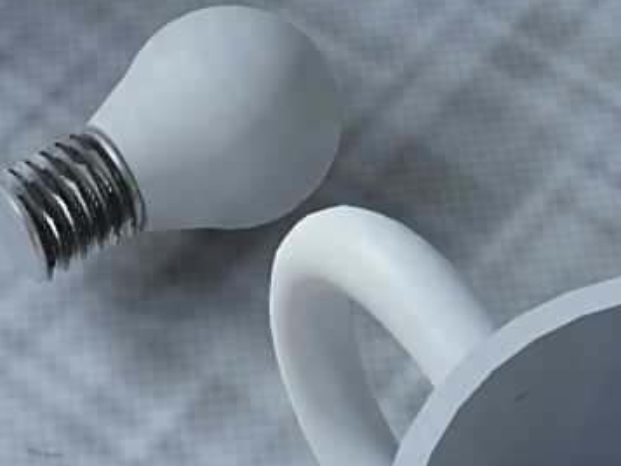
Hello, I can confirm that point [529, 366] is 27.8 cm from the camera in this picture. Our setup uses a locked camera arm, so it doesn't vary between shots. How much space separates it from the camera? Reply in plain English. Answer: The camera sees point [529, 366] at a depth of 27.8 cm.
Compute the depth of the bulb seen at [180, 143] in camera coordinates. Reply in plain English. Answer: The range from the camera to the bulb seen at [180, 143] is 37.8 cm.
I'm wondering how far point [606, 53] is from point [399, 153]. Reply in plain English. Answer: Between point [399, 153] and point [606, 53], the distance is 5.5 cm.
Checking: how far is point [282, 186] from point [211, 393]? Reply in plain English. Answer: The straight-line distance between point [282, 186] and point [211, 393] is 4.2 cm.
